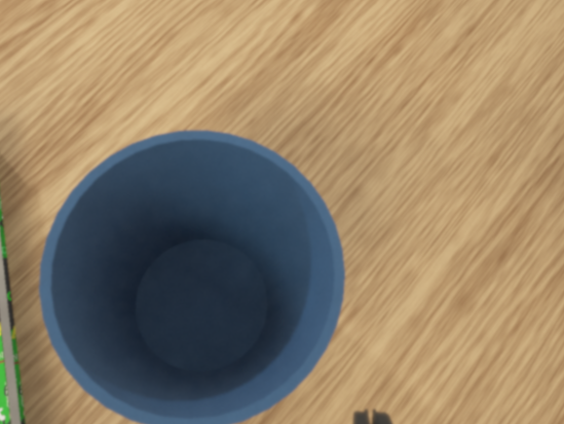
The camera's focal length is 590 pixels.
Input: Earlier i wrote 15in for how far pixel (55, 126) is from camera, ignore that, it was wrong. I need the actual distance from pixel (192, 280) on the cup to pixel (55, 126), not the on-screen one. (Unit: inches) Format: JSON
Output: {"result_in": 3.5}
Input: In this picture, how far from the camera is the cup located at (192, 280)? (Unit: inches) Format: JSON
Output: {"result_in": 9.3}
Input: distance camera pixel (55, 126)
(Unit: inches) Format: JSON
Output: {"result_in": 9.9}
